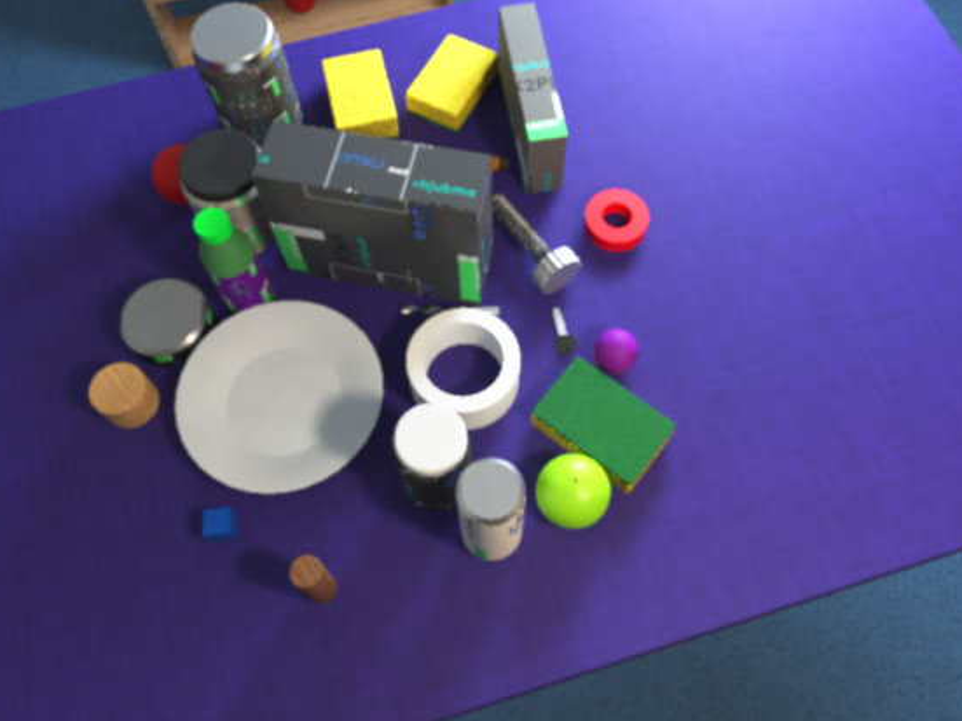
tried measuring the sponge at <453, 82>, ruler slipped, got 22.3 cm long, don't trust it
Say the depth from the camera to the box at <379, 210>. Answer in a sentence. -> It's 77.4 cm away.
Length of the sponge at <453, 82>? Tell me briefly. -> Estimated 10.5 cm.
